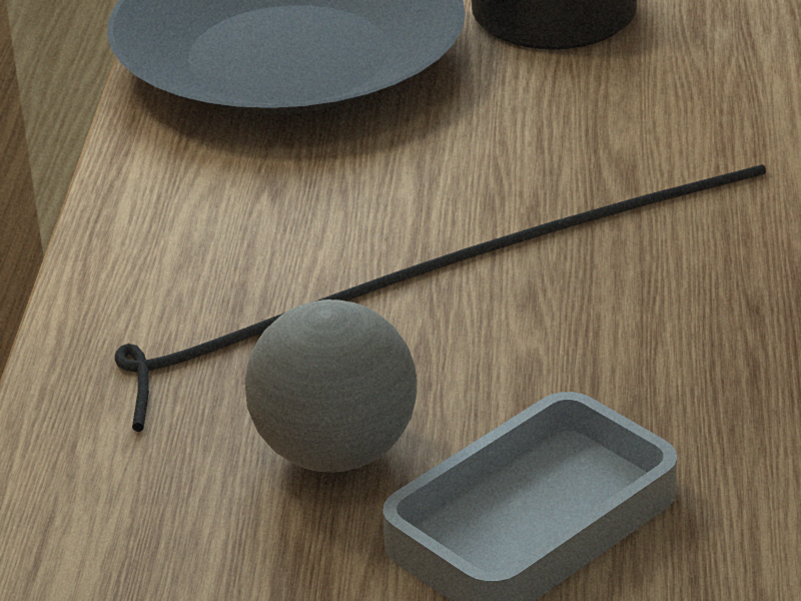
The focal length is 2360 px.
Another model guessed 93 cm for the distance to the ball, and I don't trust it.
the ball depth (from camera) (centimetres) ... 88.2
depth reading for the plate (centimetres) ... 119.8
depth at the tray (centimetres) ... 90.2
